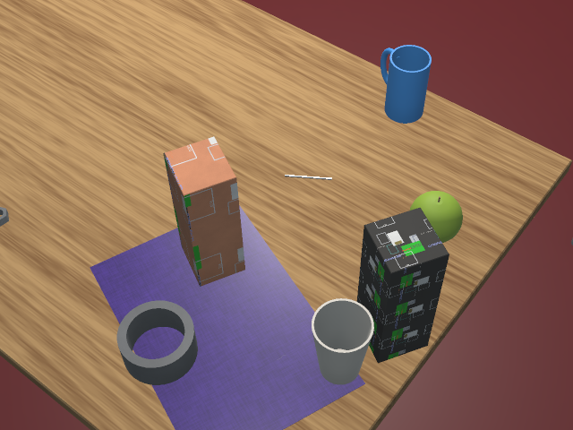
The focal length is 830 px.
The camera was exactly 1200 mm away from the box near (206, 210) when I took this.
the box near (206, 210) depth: 1200 mm
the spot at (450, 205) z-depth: 1335 mm
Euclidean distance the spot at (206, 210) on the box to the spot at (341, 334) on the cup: 274 mm
